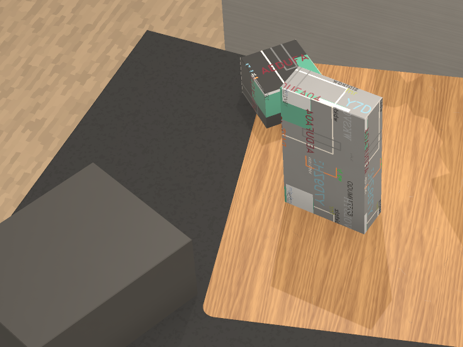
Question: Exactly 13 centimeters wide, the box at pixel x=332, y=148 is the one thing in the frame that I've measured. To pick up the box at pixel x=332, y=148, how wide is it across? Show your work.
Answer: True size = 13.0 cm (given)
Answer: 13.0 cm
